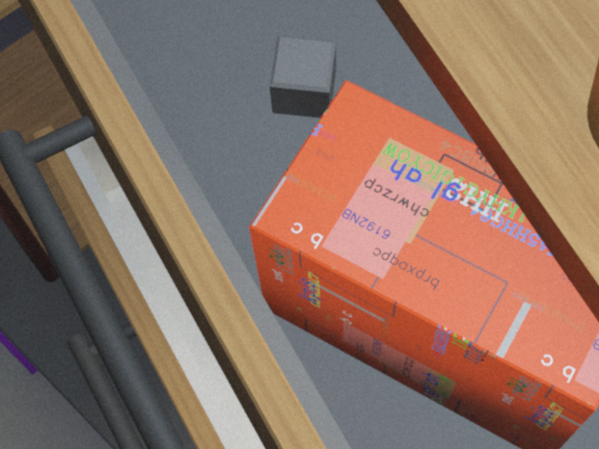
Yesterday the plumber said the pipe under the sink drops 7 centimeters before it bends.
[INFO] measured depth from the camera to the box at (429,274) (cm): 33
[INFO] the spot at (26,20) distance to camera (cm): 99
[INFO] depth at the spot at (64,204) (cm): 91
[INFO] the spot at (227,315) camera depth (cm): 33
